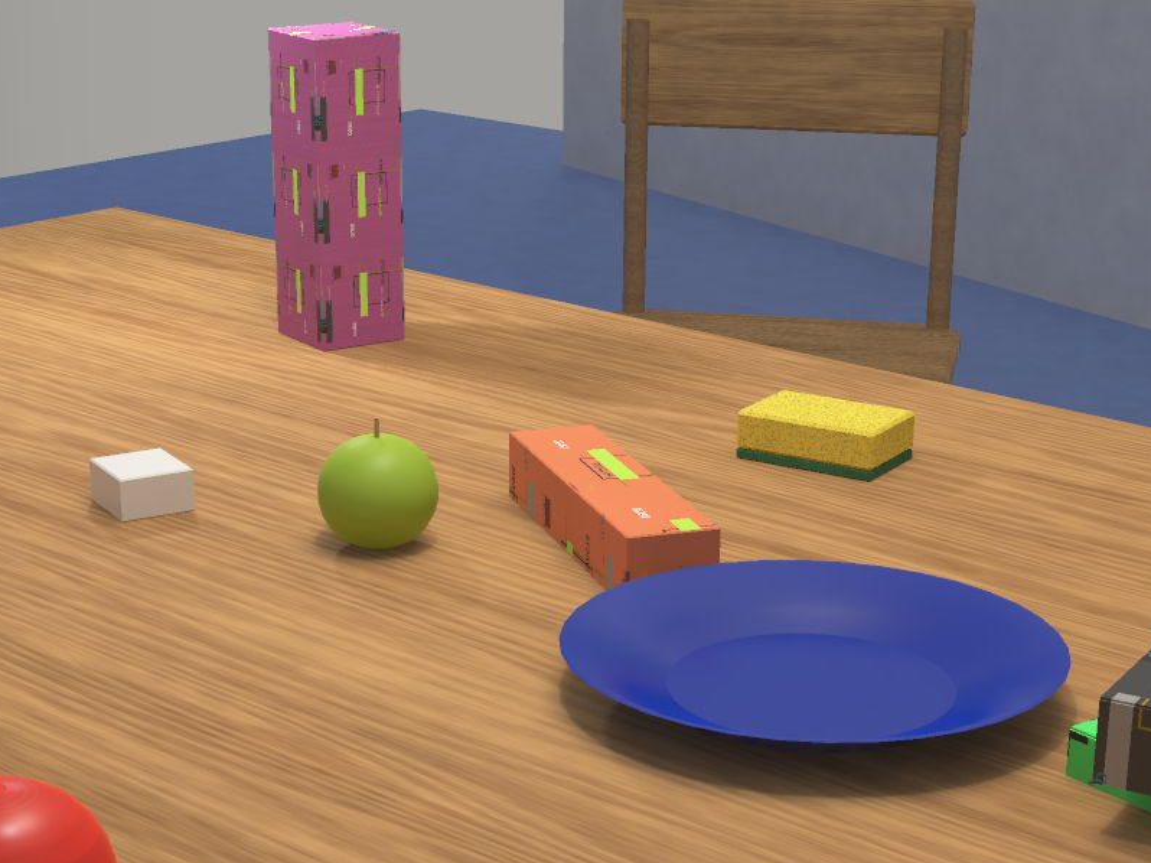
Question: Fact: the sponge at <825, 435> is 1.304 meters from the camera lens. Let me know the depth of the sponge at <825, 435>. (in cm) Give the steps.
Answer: Depth = 130.4 cm (given)
There's nothing to calculate: the depth is 130.4 cm.
